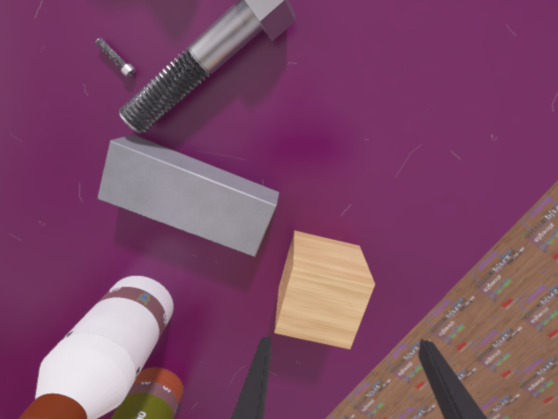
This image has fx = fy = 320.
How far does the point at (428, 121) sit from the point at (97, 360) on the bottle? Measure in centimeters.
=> It comes to 25.2 centimetres.
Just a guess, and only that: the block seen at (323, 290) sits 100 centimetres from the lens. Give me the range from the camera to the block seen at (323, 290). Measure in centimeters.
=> Roughly 19.8 centimetres.
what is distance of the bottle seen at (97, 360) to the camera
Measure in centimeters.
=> Roughly 19 centimetres from the viewpoint.
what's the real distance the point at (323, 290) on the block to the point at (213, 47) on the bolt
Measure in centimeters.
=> approx 15.7 centimetres
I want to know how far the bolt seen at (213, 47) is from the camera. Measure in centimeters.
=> The depth is 17.7 centimetres.
